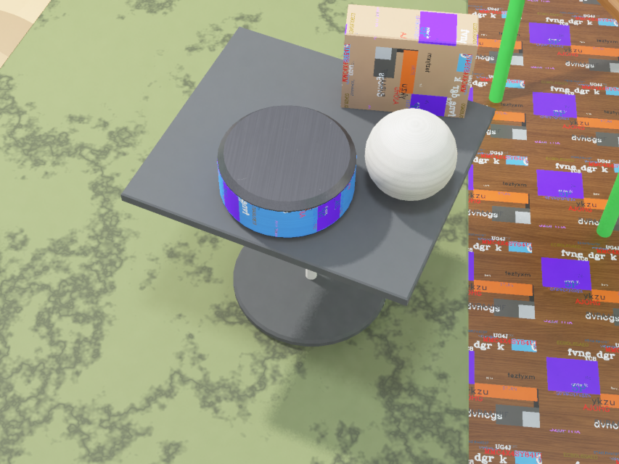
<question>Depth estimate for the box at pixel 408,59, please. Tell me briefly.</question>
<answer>26.8 inches from the camera.</answer>
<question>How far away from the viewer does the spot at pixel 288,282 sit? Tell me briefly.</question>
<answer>Approximately 32 inches.</answer>
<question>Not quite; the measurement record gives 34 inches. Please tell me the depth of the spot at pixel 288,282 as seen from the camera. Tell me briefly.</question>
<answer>Based on your figure, 34 inches.</answer>
